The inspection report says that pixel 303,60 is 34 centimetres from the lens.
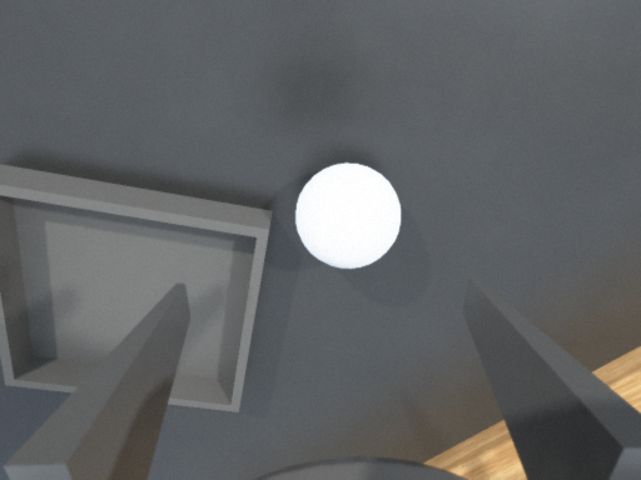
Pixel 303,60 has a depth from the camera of 34 centimetres.
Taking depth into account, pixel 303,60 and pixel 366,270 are 20 centimetres apart.
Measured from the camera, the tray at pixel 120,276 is 42.2 centimetres away.
